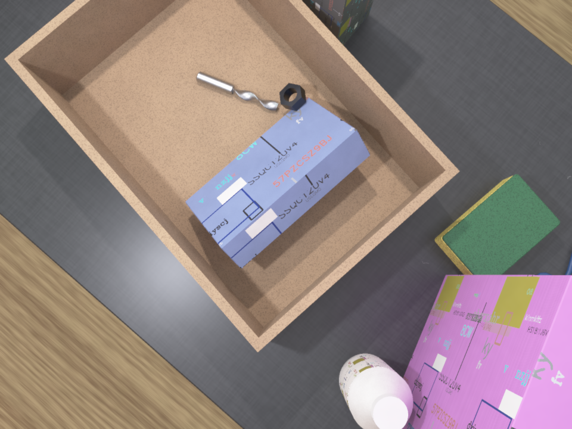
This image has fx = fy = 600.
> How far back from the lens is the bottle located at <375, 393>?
approximately 0.537 m
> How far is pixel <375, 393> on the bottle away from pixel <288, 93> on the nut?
approximately 0.335 m
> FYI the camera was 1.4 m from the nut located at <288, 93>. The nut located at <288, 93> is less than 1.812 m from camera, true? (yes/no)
yes
